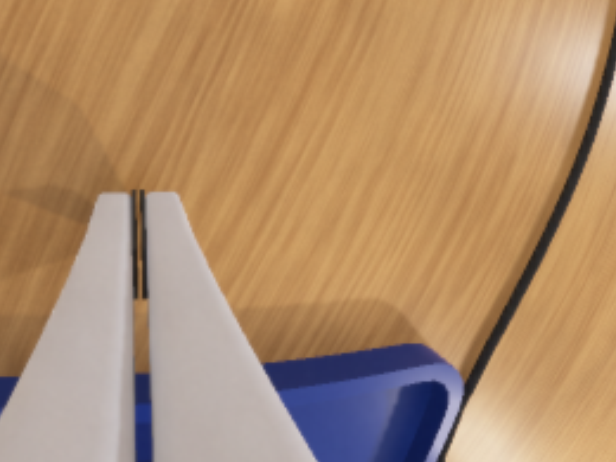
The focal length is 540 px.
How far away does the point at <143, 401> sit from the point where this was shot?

Approx. 11.1 cm.

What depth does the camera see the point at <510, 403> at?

Approx. 20.7 cm.

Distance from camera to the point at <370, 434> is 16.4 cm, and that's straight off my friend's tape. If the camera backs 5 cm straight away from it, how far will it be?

21.4 cm.

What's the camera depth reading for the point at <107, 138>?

Approx. 9.9 cm.

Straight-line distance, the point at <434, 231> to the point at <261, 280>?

Approx. 5.2 cm.

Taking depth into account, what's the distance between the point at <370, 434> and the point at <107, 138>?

Approx. 12.1 cm.

